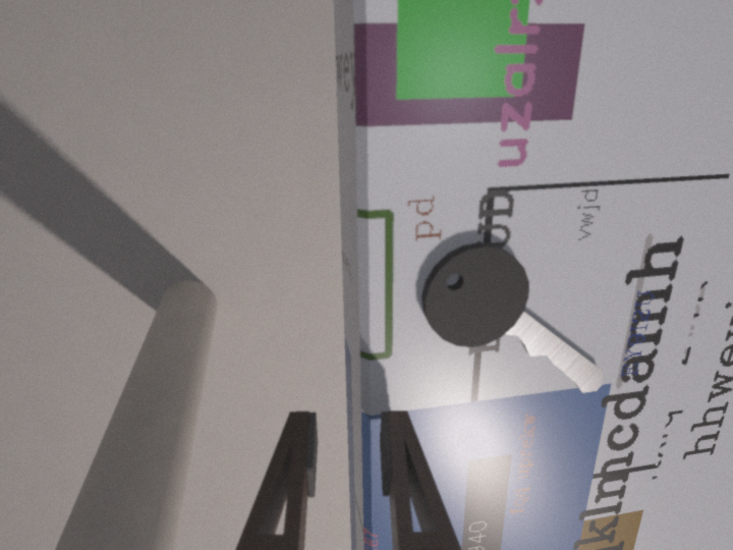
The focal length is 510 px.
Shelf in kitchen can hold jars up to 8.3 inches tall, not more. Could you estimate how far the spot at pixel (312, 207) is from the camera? 33 inches
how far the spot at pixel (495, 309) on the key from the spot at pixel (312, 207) 29.1 inches
